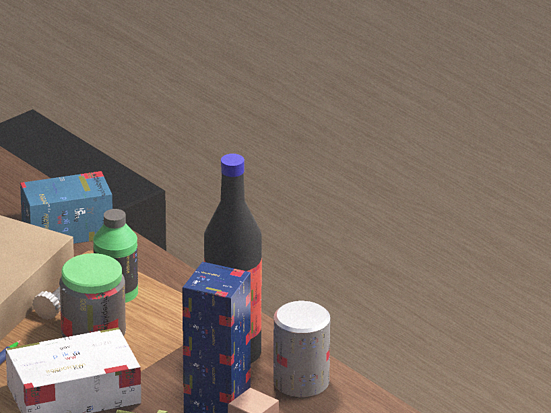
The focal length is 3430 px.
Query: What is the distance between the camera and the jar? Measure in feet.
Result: 15 feet
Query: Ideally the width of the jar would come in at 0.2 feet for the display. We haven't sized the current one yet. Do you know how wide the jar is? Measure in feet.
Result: 0.3 feet
